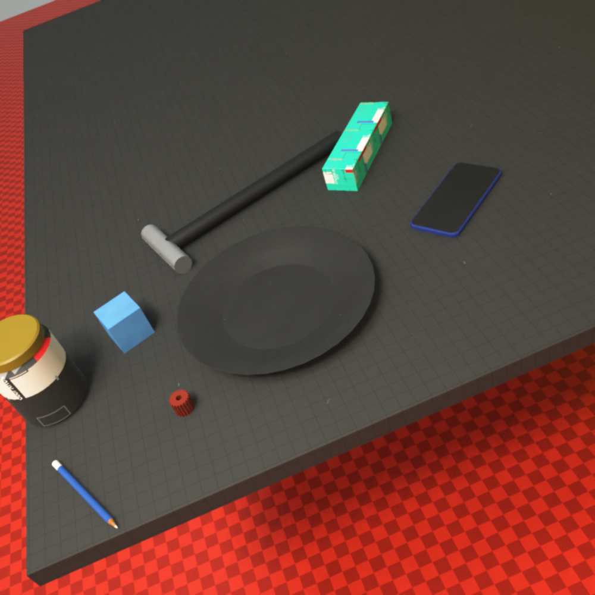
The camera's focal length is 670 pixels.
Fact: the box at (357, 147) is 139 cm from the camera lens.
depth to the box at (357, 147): 139 cm
